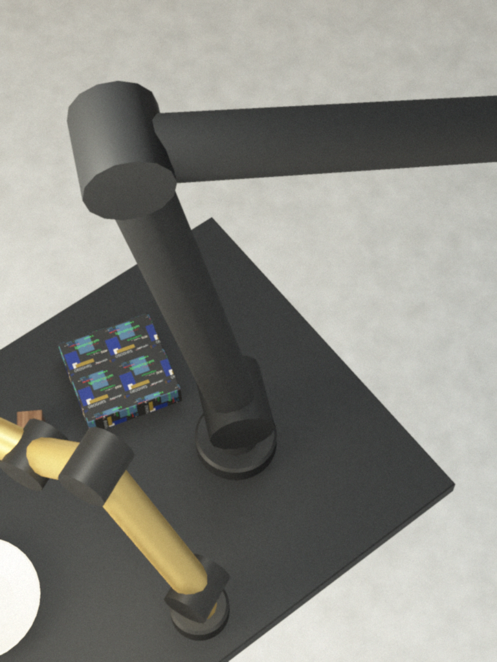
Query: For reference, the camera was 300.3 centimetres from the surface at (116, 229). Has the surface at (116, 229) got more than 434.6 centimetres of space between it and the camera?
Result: no
